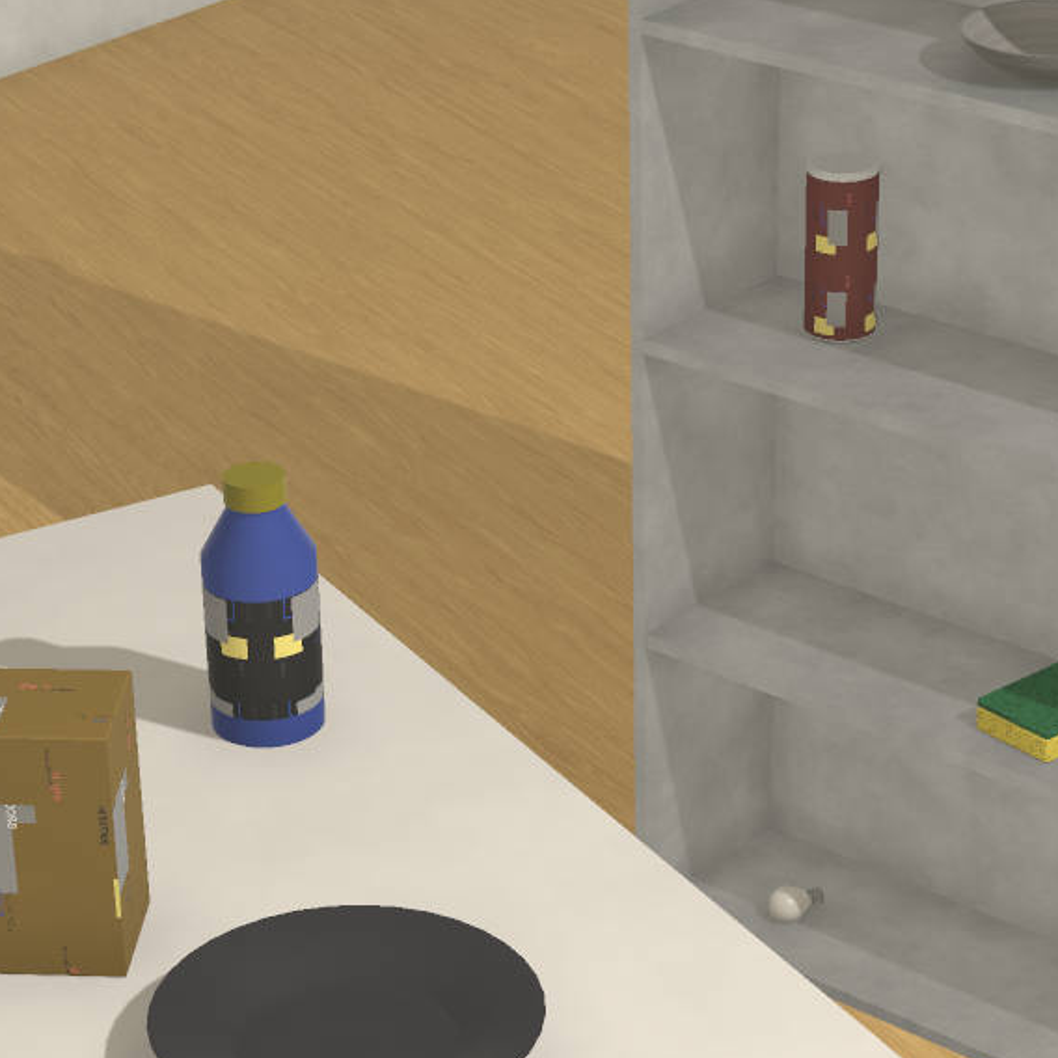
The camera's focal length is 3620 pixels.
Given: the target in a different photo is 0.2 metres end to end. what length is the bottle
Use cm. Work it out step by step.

Depth ≈ 173.0 cm
Opposite edges: (252, 462), (270, 746)
Apparent span = √((270 − 252)² + (746 − 462)²) = 285 px
Real span = depth × apparent span ÷ focal length = 173.0 × 285 ÷ 3620 = 13.6 cm
